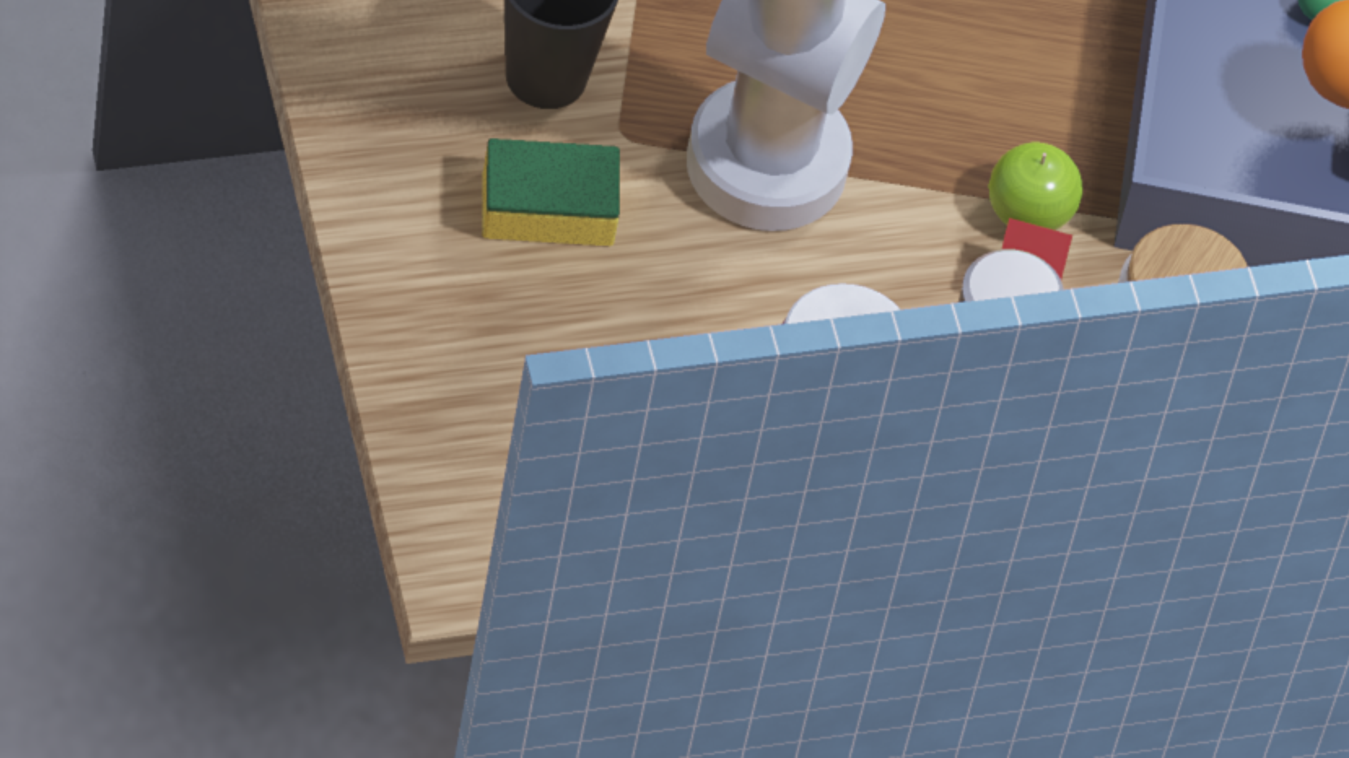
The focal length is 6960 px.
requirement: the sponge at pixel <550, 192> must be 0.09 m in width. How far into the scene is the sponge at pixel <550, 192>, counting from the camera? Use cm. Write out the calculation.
Physical span ≈ 8.9 cm
Opposite edges: (484, 188), (619, 196)
Span in the image = √((619 − 484)² + (196 − 188)²) = 135 px
Depth = focal length × physical span ÷ span in the image = 6960 × 8.9 ÷ 135 = 458.8 cm
